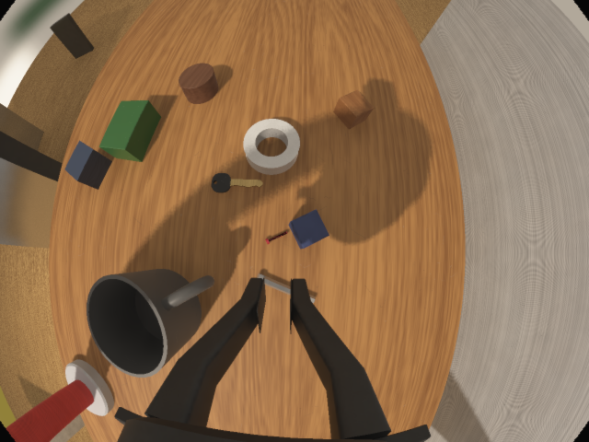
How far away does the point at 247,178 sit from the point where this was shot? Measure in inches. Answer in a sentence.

The depth of the point at 247,178 is 8.5 inches.

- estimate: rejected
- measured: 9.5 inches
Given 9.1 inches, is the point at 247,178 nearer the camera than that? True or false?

False.

